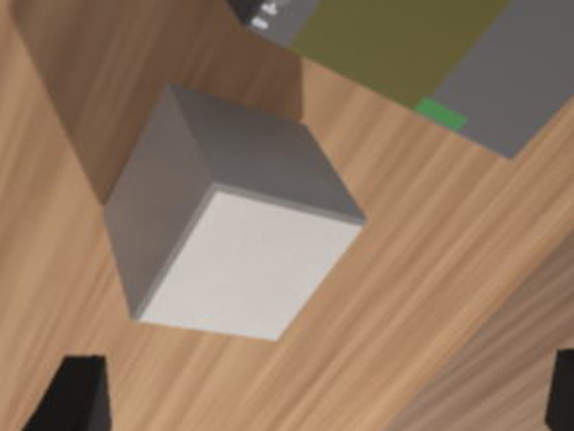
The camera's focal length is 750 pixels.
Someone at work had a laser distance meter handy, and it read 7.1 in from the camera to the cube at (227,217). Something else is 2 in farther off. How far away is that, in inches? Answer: 9.1 in
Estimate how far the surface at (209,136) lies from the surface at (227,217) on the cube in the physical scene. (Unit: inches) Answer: 0.9 in
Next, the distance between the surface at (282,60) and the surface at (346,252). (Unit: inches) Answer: 3.6 in
